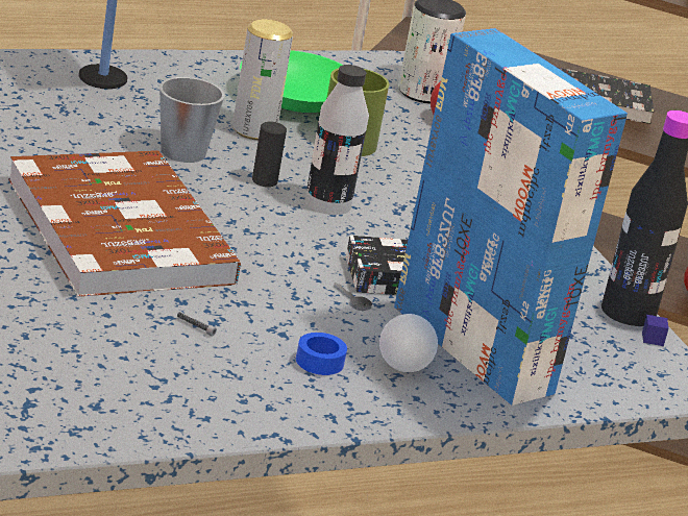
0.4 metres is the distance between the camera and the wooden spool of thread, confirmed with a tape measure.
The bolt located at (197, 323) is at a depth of 1.9 metres.
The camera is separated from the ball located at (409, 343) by 1.9 metres.
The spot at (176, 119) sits 2.2 metres from the camera.
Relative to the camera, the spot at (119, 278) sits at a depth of 2 metres.
